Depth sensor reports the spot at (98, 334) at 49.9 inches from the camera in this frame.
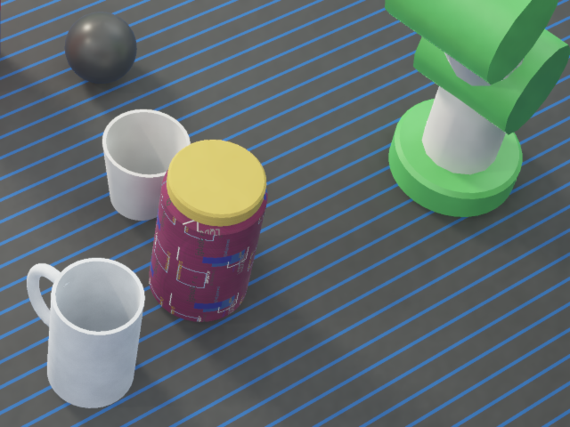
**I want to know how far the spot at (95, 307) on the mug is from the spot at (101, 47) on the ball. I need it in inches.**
11.4

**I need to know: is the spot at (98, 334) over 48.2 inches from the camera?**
Yes

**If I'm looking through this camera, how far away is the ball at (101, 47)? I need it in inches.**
60.1

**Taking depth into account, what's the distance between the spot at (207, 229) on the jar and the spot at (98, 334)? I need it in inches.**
5

